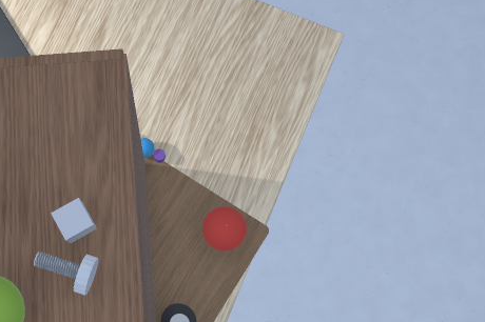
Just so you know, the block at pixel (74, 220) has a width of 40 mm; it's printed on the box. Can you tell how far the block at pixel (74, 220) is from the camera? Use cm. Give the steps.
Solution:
Actual size ≈ 4.0 cm (as stated)
Opposite edges: (59, 229), (87, 213)
Size in pixels = sqrt((87 - 59)^2 + (229 - 213)^2) = 32 px
Focal length ≈ 580 px
Depth = focal length * actual size / size in pixels = 580 * 4.0 / 32 = 72.5 cm
